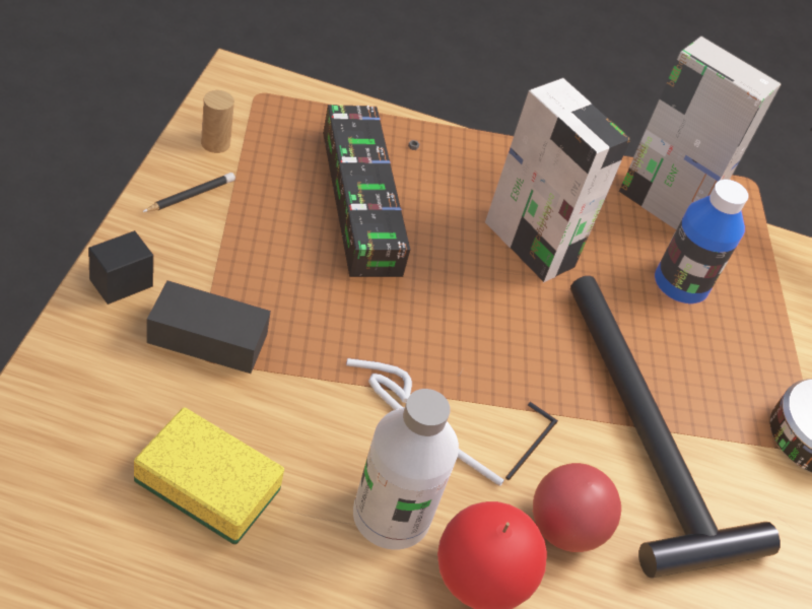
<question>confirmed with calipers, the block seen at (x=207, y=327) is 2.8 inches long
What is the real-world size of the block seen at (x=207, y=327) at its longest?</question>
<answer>That's given as 2.8 inches.</answer>
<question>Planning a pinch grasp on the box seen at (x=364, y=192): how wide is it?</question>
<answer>1.7 inches wide.</answer>
